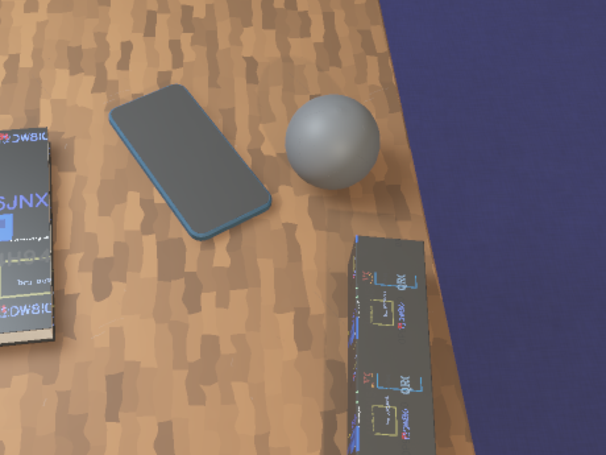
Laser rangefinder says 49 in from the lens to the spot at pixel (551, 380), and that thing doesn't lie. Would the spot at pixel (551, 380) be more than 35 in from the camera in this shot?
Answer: yep
